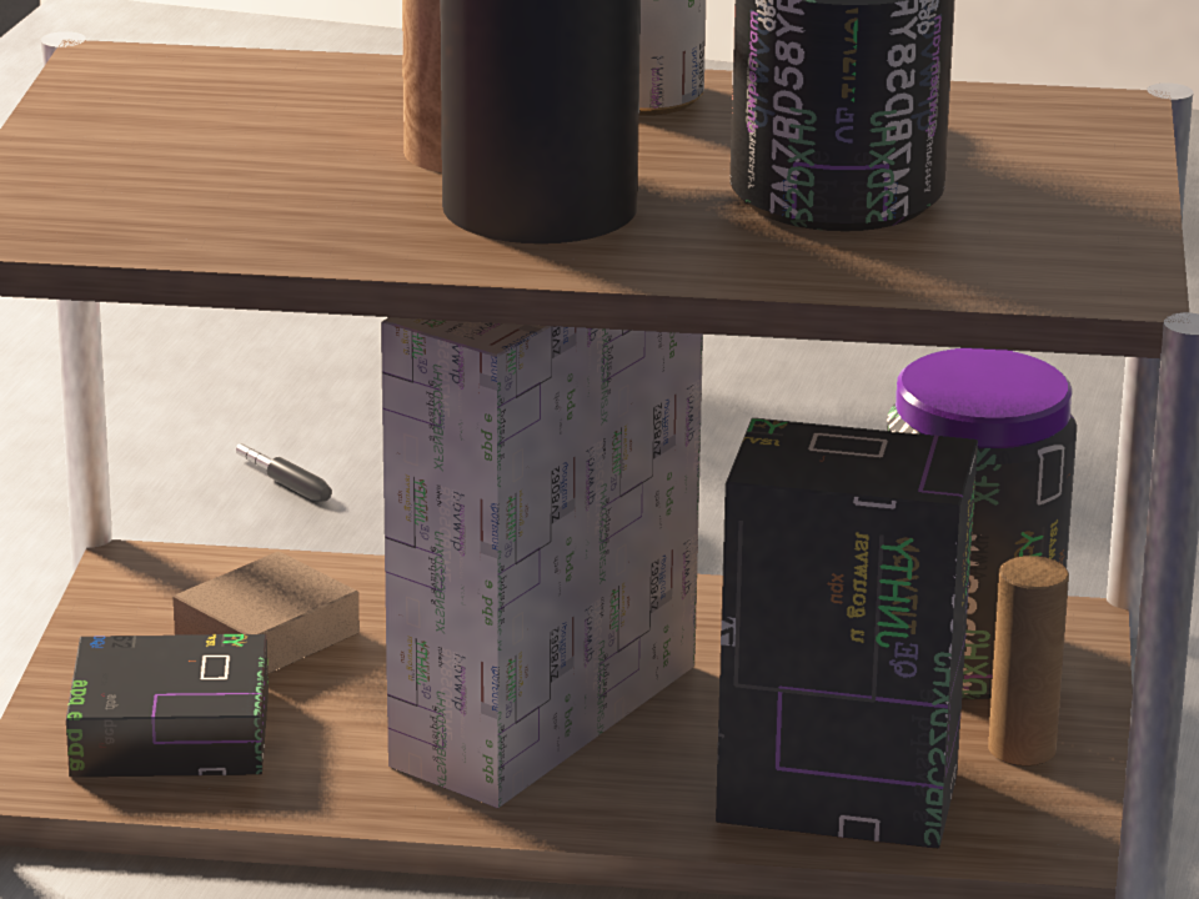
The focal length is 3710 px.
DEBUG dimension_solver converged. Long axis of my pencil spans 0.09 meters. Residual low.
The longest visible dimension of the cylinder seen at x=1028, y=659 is 0.09 meters.
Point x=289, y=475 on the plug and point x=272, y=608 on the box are 0.2 meters apart.
